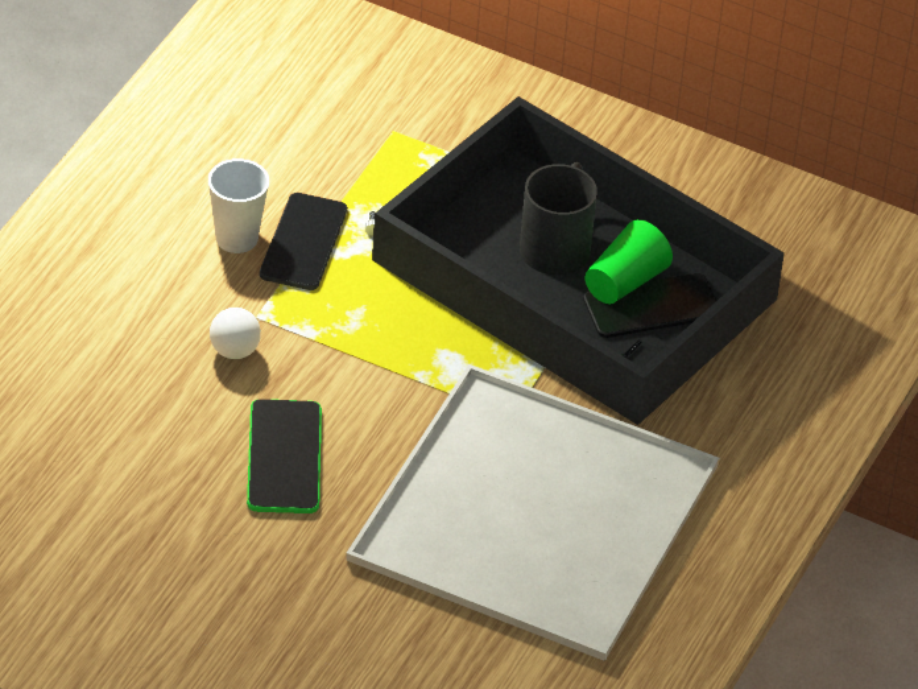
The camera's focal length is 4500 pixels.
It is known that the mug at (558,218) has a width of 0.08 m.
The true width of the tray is 0.3 m.
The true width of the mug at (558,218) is 0.08 m.
